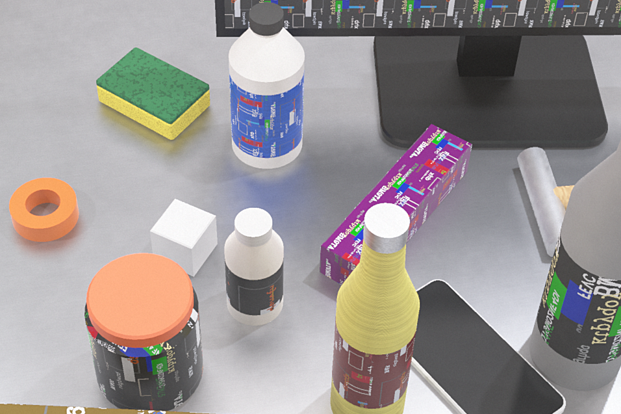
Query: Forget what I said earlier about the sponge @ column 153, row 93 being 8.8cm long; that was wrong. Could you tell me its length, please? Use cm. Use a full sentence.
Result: The longest visible dimension of the sponge @ column 153, row 93 is 10.1cm.
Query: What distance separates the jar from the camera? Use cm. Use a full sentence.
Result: Measured from the camera, the jar is 90.3cm away.
